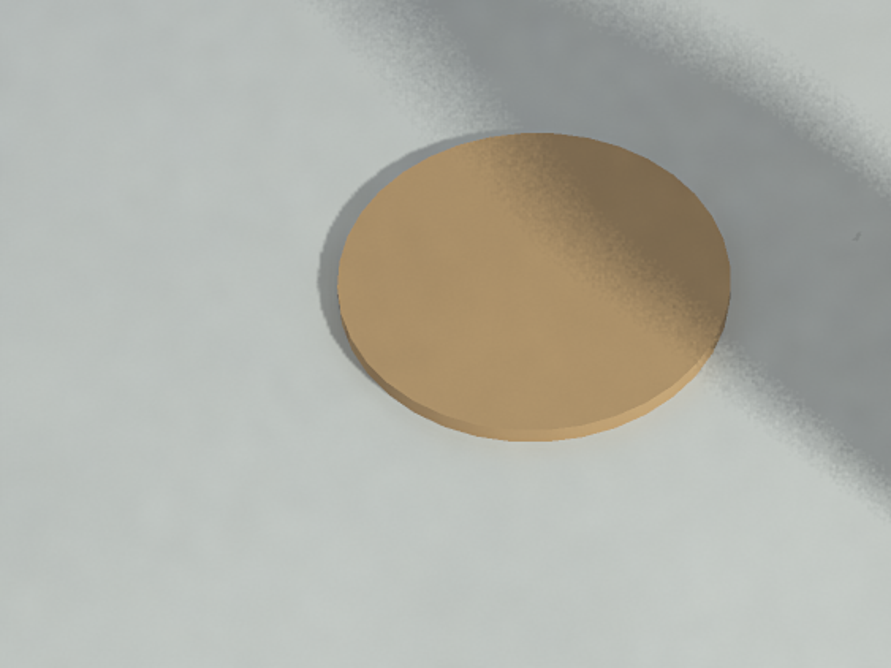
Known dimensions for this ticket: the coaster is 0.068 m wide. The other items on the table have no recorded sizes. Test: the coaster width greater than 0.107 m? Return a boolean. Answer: False
